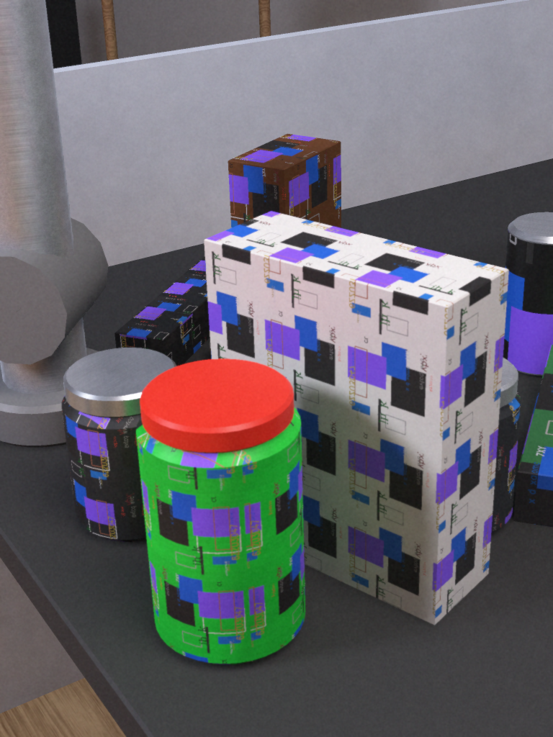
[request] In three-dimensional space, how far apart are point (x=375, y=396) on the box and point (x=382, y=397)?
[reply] about 0.5 centimeters
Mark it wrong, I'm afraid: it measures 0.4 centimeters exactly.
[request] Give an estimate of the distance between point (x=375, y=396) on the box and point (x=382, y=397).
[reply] 0.4 centimeters
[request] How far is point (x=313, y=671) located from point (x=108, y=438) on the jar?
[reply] about 15.8 centimeters
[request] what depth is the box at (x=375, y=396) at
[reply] about 51.7 centimeters
